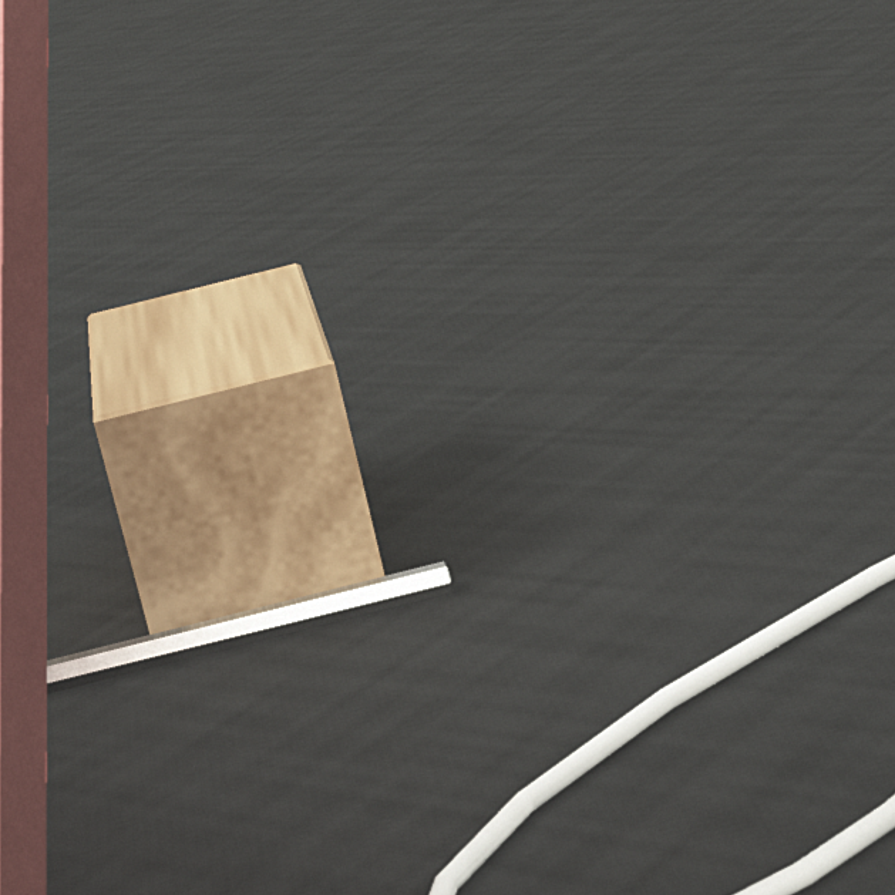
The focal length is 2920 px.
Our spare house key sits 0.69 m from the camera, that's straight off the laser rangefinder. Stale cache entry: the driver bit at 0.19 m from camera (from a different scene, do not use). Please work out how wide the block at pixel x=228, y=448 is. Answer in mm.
39mm
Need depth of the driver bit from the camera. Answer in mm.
471mm
